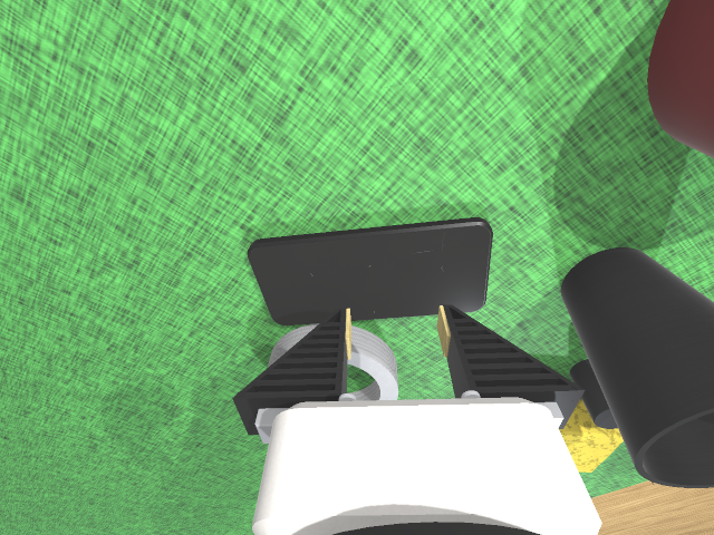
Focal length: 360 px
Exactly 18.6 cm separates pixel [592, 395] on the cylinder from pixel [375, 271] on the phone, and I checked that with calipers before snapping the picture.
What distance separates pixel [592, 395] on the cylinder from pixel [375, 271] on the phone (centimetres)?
18.6 cm
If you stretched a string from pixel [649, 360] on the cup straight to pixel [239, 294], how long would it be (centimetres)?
around 23.1 cm
